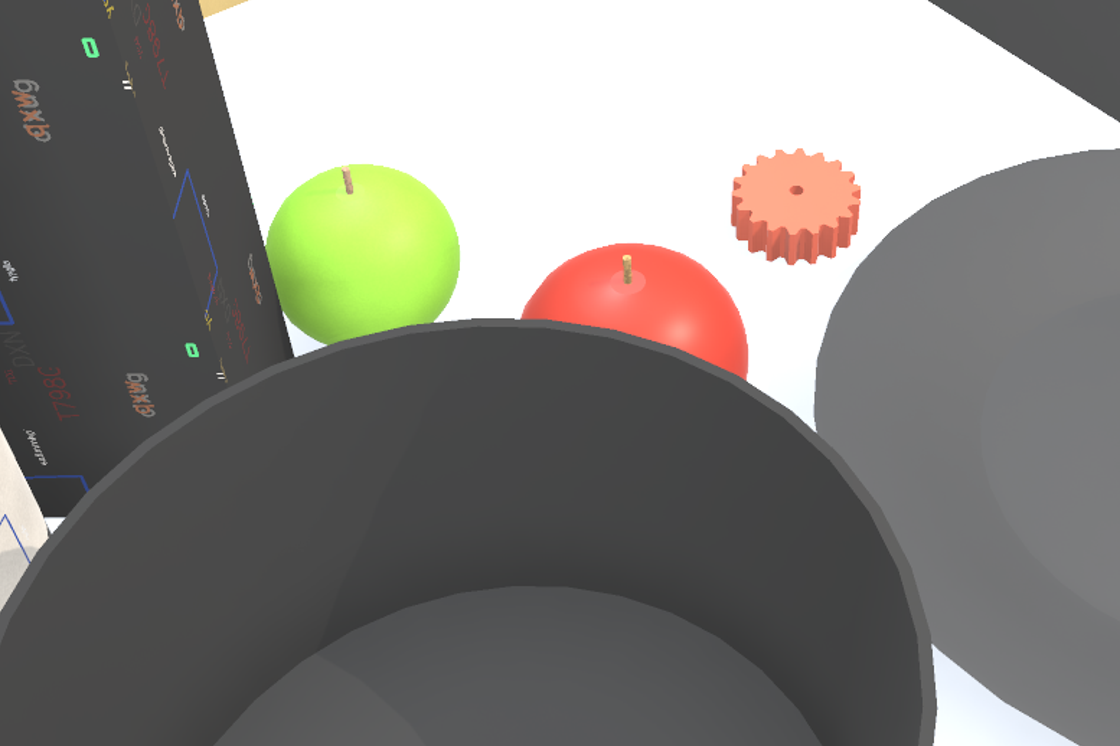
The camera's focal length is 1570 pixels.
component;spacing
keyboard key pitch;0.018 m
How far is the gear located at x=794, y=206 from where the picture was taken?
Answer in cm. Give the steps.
Real span ≈ 4.7 cm
Endpoints: (731, 206), (859, 206)
Span in the image = 859 - 731 = 128 px
Distance = focal length × real span / span in the image = 1570 × 4.7 / 128 = 57.6 cm
